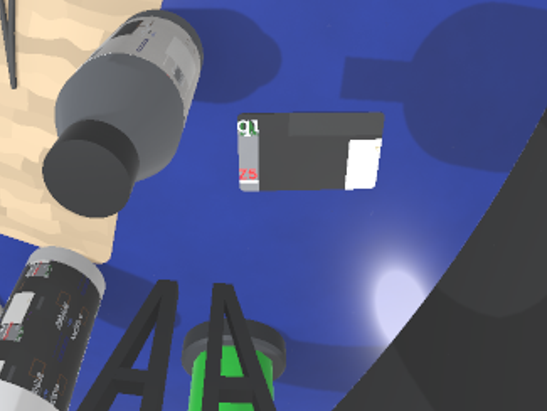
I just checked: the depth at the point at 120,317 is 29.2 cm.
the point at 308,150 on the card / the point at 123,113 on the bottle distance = 11.6 cm
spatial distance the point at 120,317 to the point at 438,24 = 26 cm
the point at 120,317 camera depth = 29.2 cm
